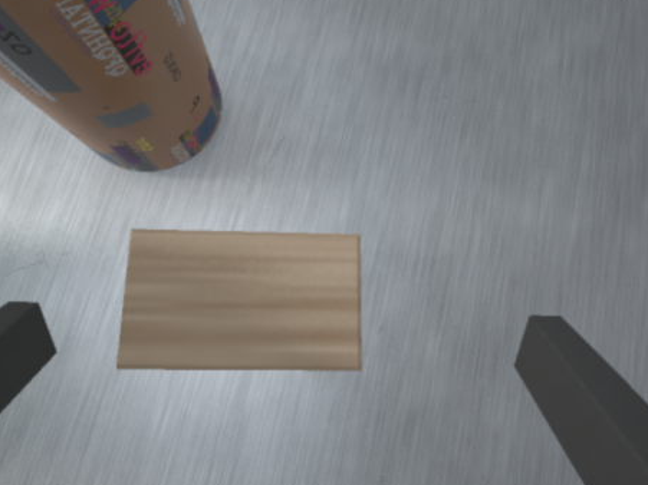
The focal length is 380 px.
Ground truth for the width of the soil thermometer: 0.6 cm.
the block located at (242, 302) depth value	10.8 cm
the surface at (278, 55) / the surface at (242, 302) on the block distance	10.4 cm
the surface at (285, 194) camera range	14.4 cm
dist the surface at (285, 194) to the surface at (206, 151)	3.5 cm
